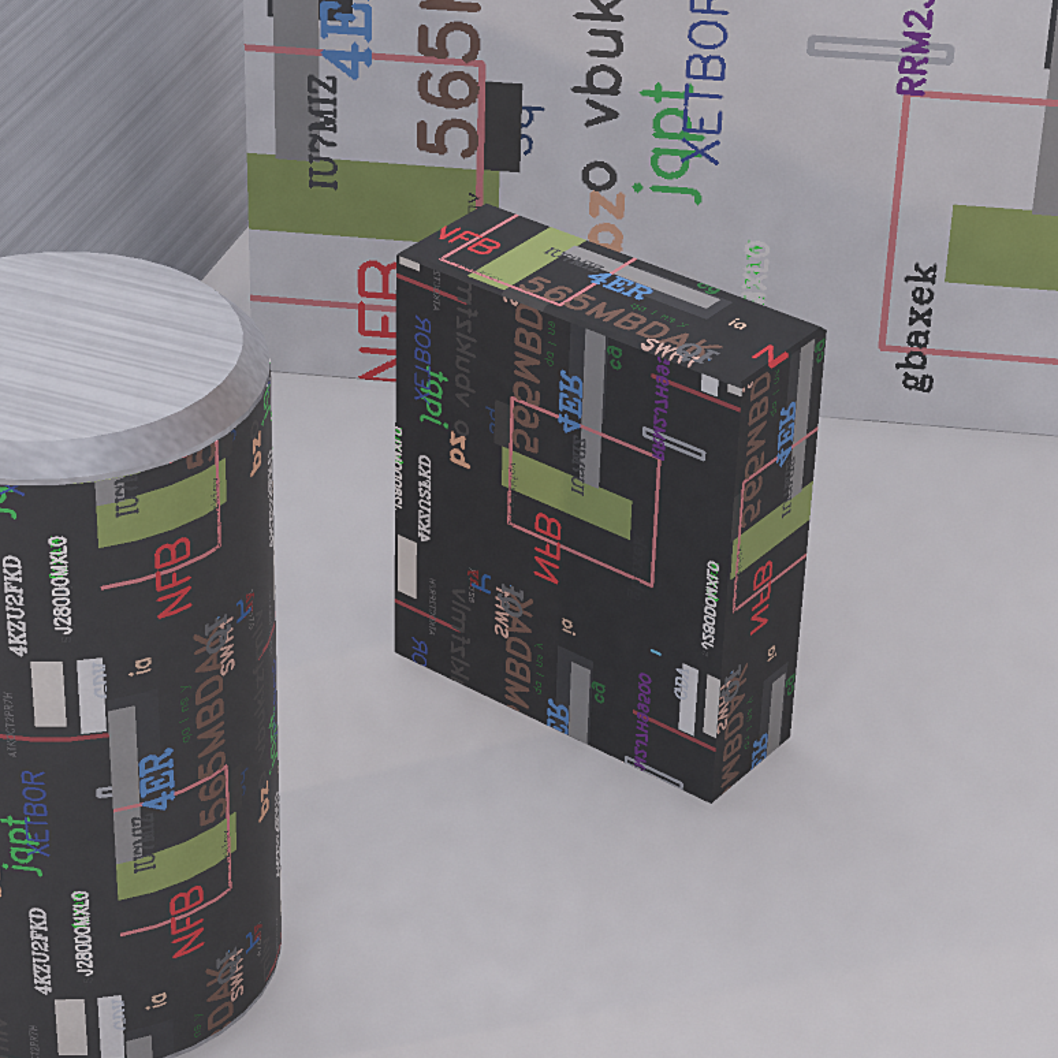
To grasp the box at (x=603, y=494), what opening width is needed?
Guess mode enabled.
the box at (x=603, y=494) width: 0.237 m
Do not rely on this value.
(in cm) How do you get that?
Depth ≈ 56.6 cm
Endpoints: (395, 485), (808, 522)
Size in the image = √((808 - 395)² + (522 - 485)²) = 415 px
Focal length ≈ 3060 px
Physical size = depth · size in the image / focal length = 56.6 · 415 / 3060 = 7.7 cm
